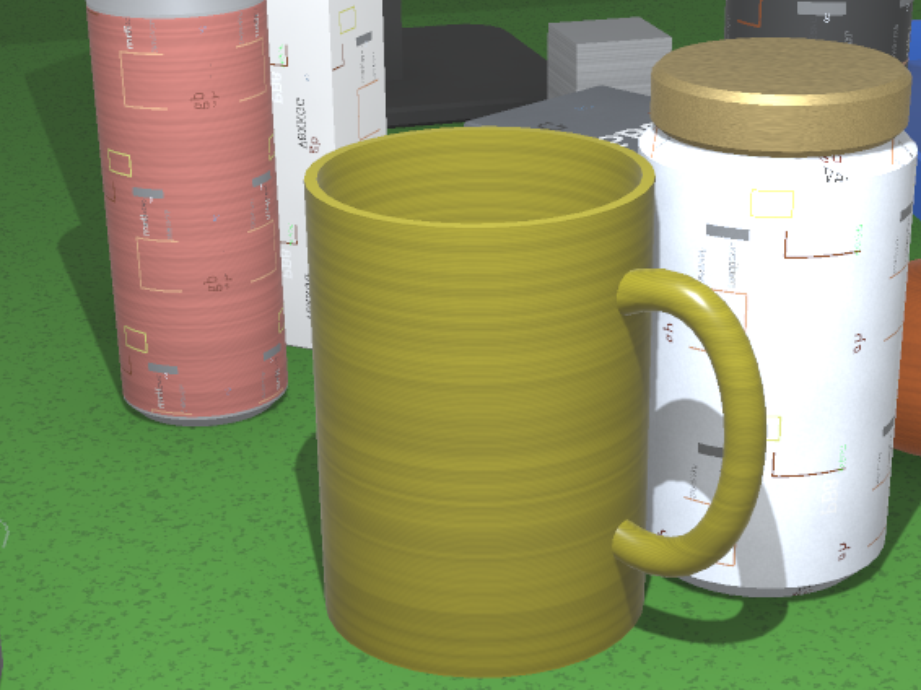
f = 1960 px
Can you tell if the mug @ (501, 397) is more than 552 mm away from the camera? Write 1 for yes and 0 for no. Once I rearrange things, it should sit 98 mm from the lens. 0
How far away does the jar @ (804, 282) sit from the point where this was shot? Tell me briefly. 468 mm, roughly.
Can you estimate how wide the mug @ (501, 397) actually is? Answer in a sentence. I'd say 108 mm.
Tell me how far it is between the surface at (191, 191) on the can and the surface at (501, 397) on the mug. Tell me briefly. About 175 mm, straight-line.
